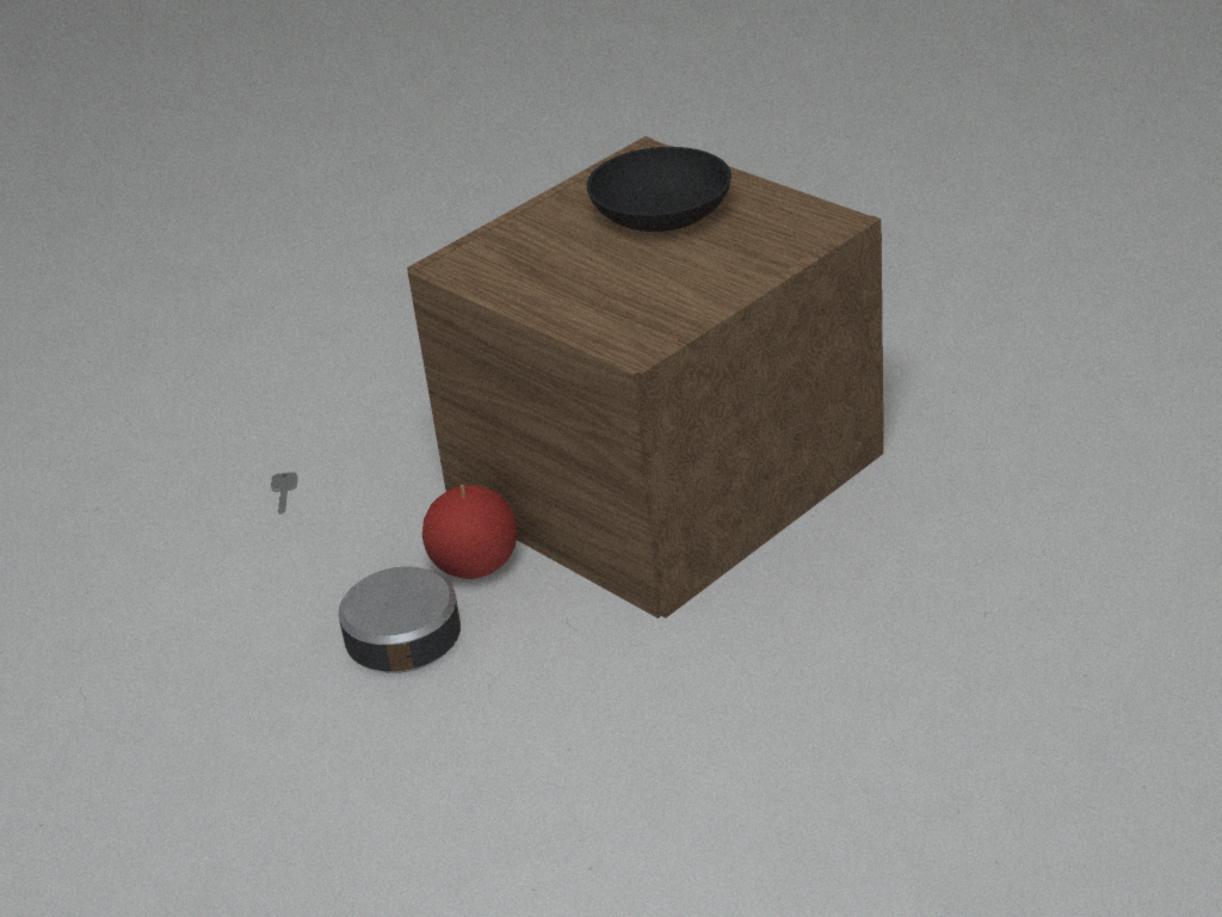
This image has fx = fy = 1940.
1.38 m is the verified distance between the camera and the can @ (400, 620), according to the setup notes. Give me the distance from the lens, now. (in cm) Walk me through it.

Distance = 138.0 cm (your figure)
No estimate is needed, so the answer is 138.0 cm.
